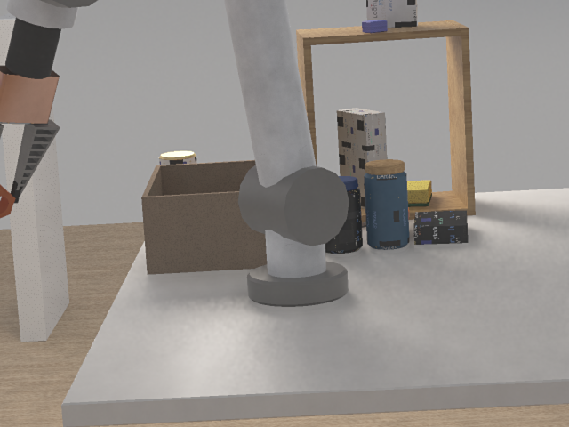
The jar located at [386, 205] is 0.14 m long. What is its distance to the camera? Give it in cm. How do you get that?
Actual size ≈ 14.0 cm (your figure)
Edge pixels: (384, 159), (388, 249)
Size in pixels = √((388 − 384)² + (249 − 159)²) = 90 px
Focal length ≈ 1660 px
Depth = focal length × actual size ÷ size in pixels = 1660 × 14.0 ÷ 90 = 258.2 cm
